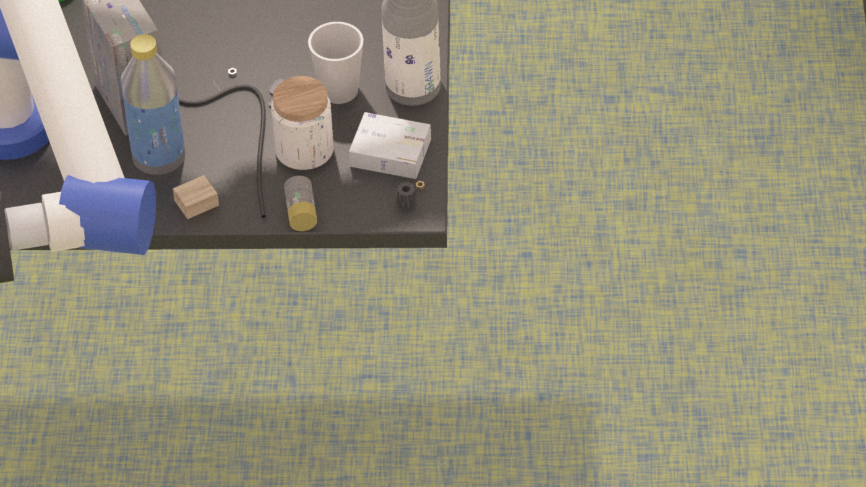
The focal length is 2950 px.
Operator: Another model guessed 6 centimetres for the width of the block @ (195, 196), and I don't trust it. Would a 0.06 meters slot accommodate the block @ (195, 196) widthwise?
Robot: Yes
